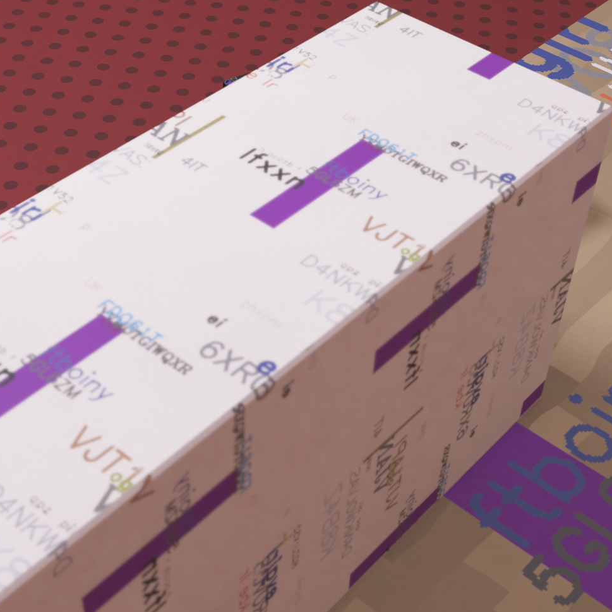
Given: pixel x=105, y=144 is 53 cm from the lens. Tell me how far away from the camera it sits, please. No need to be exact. 53 cm
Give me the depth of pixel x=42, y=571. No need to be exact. 22 cm
